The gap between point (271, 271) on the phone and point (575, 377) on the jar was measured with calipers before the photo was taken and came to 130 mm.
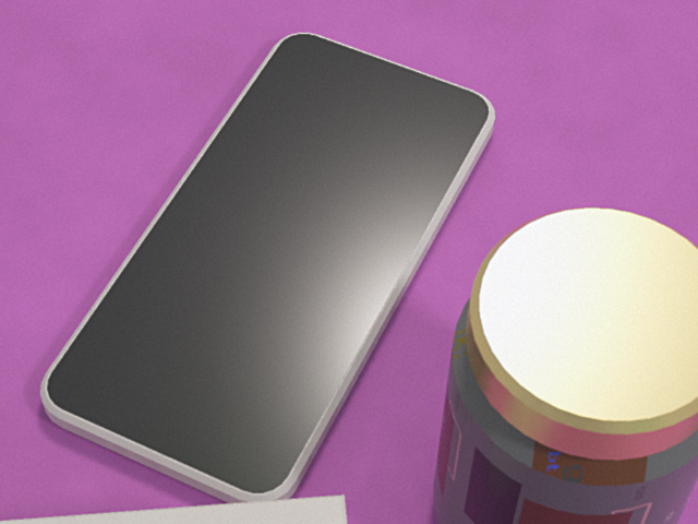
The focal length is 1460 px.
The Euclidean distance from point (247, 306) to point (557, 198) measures 97 mm.
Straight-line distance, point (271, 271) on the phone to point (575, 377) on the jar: 130 mm.
